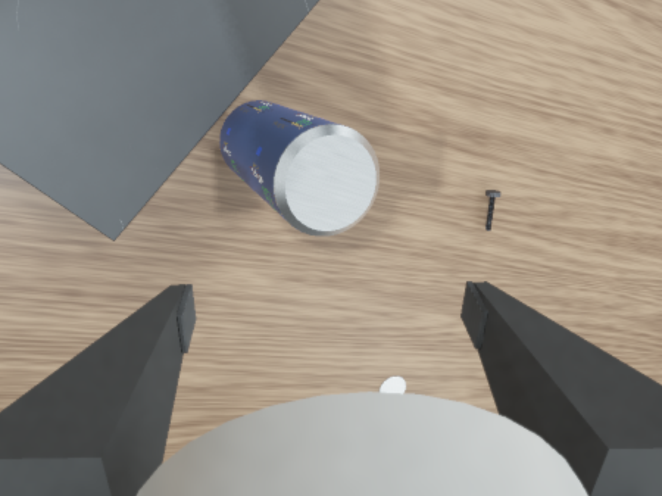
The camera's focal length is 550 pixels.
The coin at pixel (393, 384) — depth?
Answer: 482 mm from the camera.
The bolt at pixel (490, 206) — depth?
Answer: Approximately 451 mm.
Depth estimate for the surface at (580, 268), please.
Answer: The surface at (580, 268) sits about 525 mm away.
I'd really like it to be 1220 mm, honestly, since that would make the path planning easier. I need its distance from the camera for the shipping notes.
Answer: About 525 mm.
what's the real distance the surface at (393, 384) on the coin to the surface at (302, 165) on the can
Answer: Somewhere around 295 mm.
